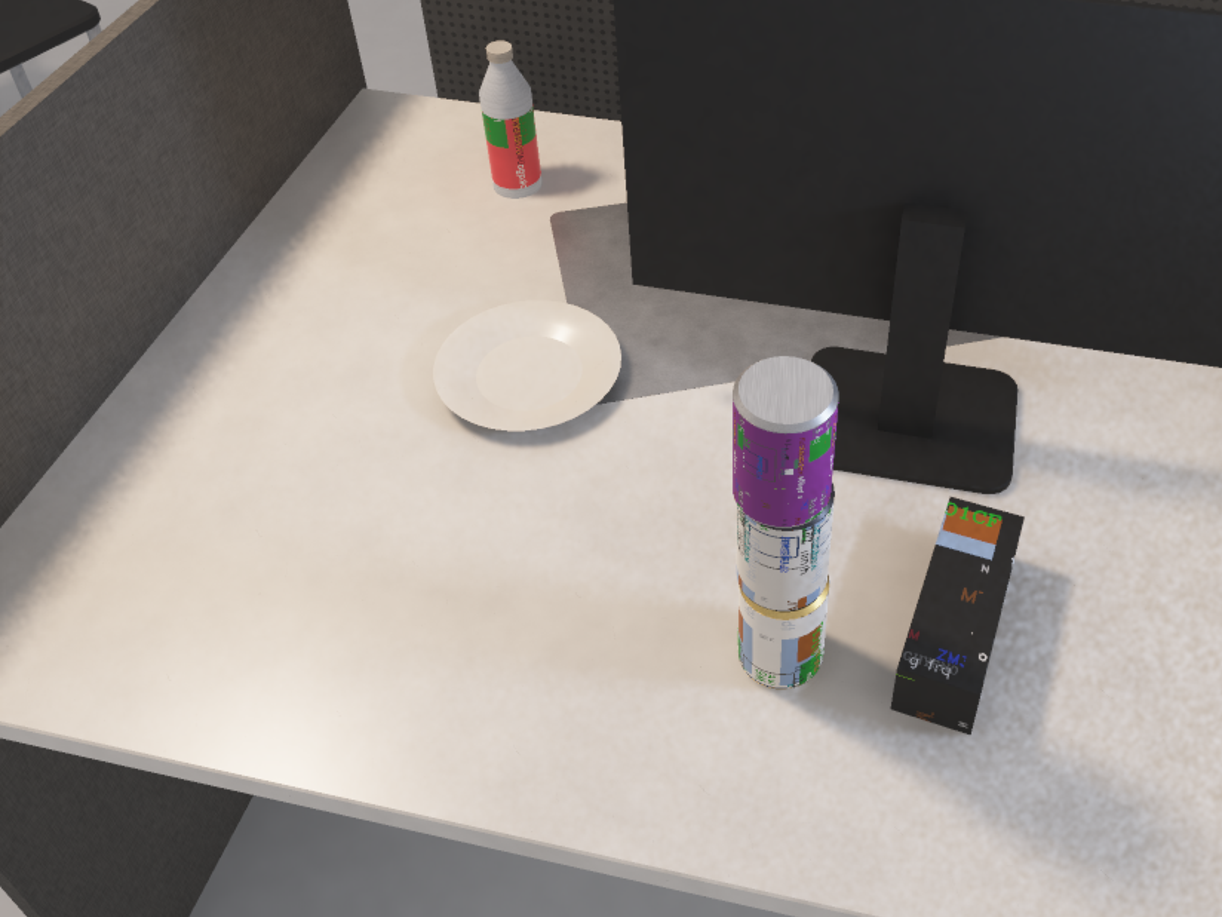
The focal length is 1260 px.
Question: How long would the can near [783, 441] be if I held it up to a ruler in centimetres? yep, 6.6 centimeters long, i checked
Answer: 6.6

